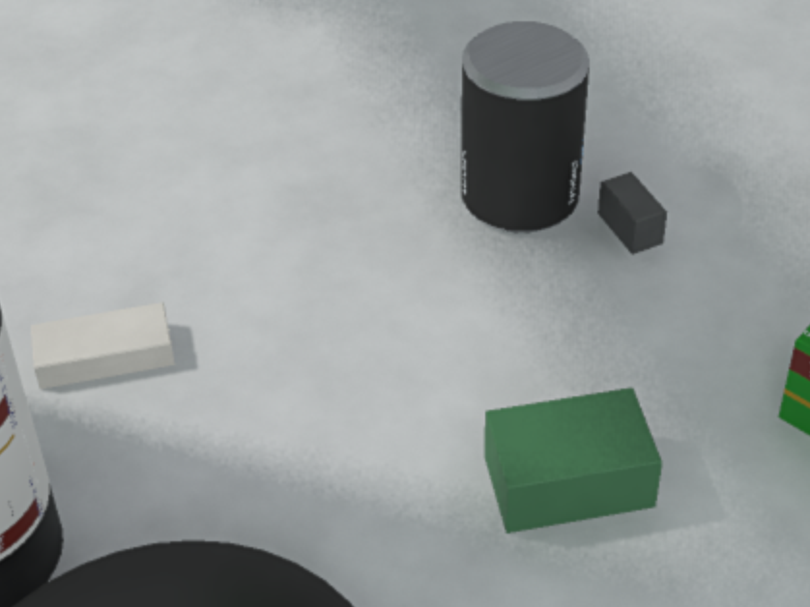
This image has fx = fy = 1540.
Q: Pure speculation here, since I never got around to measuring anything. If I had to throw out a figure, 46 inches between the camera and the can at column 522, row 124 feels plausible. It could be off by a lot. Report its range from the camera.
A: approximately 35 inches
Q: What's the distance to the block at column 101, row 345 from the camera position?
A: approximately 33 inches
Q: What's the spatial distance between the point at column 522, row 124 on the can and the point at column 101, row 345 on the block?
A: approximately 10 inches
